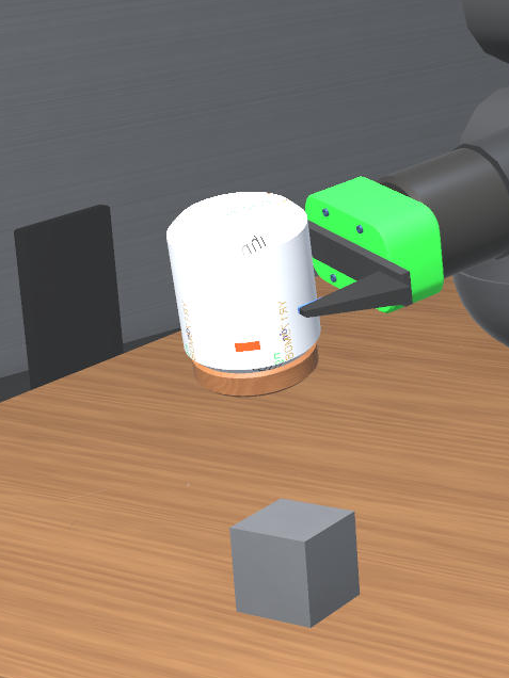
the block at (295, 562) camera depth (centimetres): 91.7
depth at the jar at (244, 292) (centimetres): 97.3
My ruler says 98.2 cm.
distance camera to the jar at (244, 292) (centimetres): 98.2
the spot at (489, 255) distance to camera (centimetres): 107.7
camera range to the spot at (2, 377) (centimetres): 446.8
